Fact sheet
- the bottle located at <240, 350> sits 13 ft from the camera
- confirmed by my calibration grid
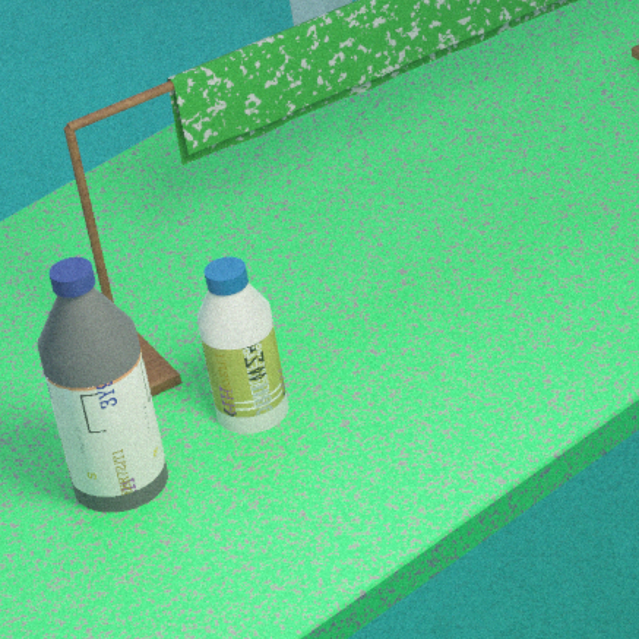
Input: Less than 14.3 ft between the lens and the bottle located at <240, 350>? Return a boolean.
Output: True
